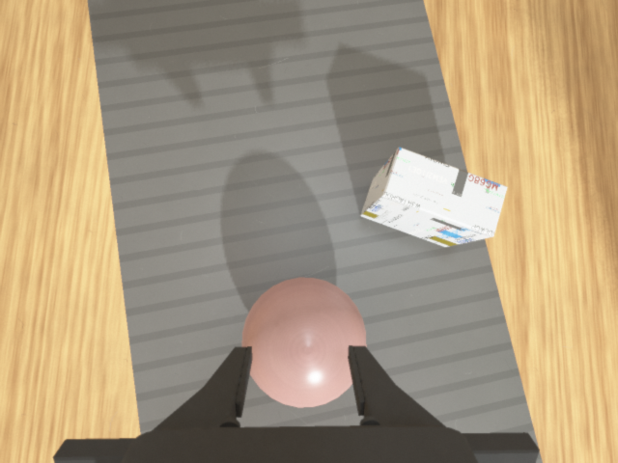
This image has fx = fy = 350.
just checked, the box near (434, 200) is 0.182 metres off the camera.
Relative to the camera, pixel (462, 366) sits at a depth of 0.228 metres.
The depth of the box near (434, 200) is 0.182 metres.
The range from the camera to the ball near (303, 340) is 0.16 metres.
